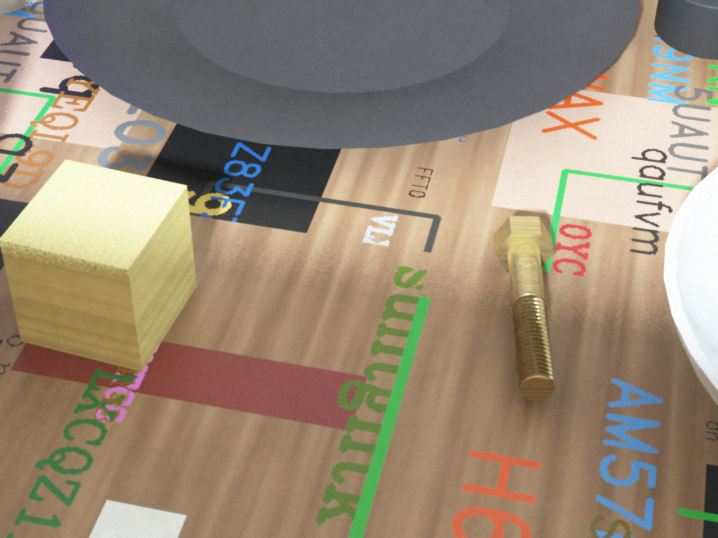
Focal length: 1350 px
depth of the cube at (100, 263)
35.9 cm

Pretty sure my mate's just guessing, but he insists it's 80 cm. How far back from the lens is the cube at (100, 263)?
35.9 cm

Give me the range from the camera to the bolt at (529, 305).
38.7 cm

